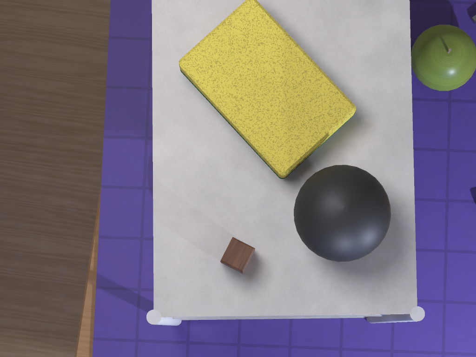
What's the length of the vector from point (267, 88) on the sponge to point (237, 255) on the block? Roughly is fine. 12 centimetres
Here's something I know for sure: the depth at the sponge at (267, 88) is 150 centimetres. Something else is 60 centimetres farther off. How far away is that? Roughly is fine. 210 centimetres
